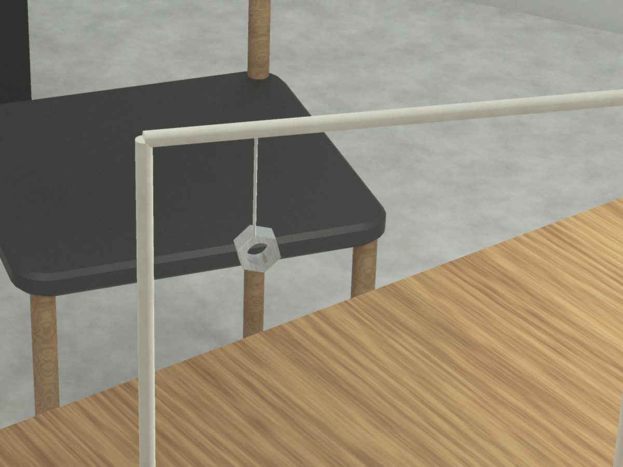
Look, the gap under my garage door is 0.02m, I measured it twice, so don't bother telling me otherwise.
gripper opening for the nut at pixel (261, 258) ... 0.03m
